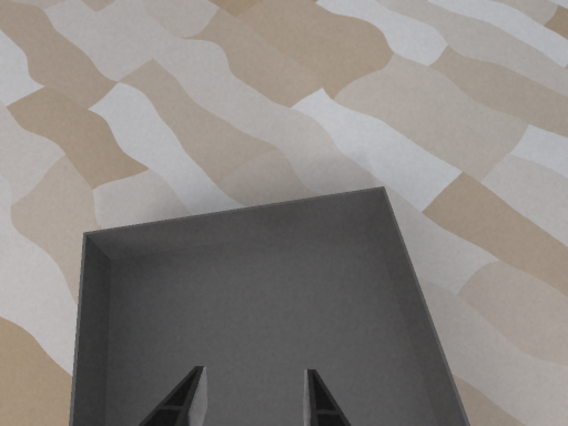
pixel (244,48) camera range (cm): 42.5
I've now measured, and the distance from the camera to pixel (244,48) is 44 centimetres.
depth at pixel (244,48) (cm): 44
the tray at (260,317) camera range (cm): 29.1
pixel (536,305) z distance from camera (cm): 29.9
